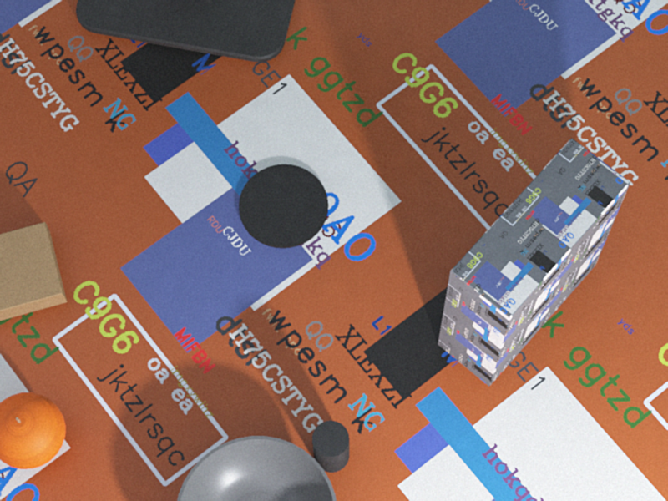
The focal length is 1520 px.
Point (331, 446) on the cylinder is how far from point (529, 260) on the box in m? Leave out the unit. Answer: 0.25
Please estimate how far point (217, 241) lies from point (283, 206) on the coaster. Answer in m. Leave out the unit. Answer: 0.07
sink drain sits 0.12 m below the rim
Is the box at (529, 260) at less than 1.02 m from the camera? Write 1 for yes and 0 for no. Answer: 0
